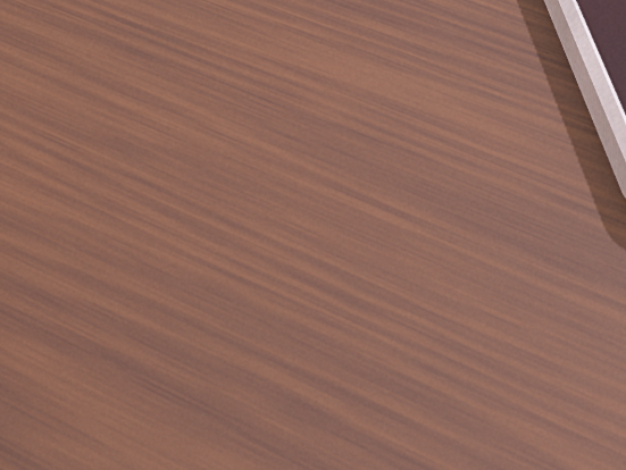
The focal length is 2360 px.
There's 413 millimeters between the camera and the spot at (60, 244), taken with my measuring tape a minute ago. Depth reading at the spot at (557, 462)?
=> 366 millimeters
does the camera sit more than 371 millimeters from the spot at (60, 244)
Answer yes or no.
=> Yes
